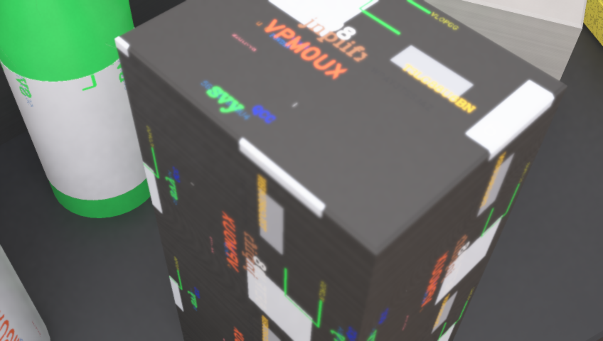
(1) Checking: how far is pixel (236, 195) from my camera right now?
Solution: 170 millimeters
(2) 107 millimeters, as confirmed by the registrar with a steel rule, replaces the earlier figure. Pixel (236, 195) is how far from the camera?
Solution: 107 millimeters
